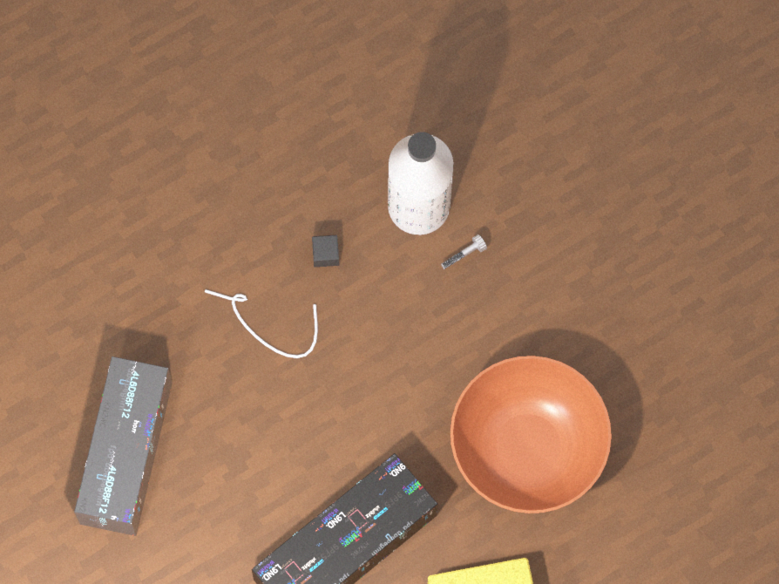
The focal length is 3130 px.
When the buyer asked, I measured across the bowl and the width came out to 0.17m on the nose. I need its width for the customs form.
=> Edge to edge, the bowl spans 0.17m.
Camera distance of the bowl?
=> Relative to the camera, the bowl sits at a depth of 3.37m.
